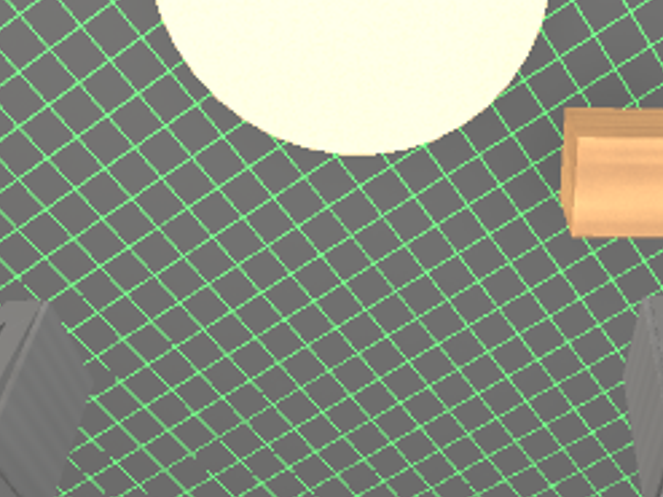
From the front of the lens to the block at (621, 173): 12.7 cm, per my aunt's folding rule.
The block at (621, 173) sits 12.7 cm from the camera.
